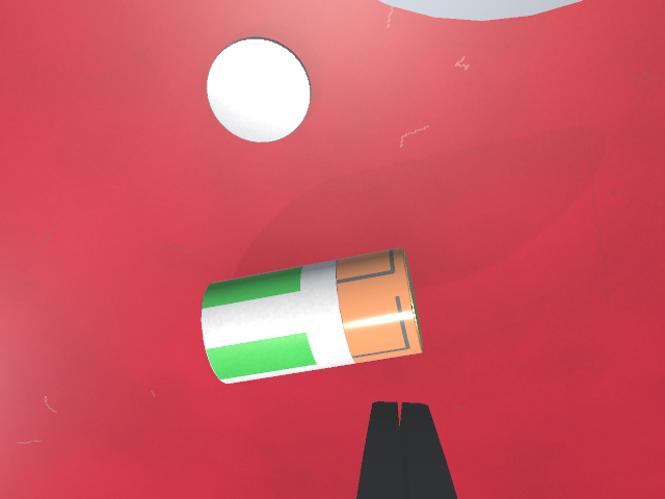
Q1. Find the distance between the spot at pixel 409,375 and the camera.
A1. 17.8 cm.

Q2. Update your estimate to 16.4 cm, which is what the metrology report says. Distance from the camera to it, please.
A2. 16.4 cm.

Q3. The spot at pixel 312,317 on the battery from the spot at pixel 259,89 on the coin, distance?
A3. 4.8 cm.

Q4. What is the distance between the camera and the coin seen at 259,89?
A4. 12.6 cm.

